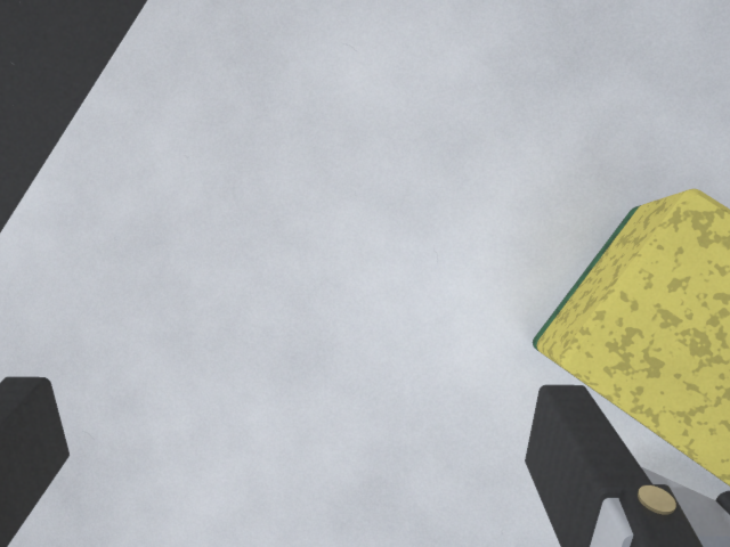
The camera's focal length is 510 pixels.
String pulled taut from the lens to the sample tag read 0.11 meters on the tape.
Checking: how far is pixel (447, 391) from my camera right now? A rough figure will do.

Around 0.18 meters

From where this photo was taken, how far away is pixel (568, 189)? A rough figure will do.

Around 0.18 meters

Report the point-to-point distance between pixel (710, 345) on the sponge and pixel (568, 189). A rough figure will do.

Around 0.07 meters

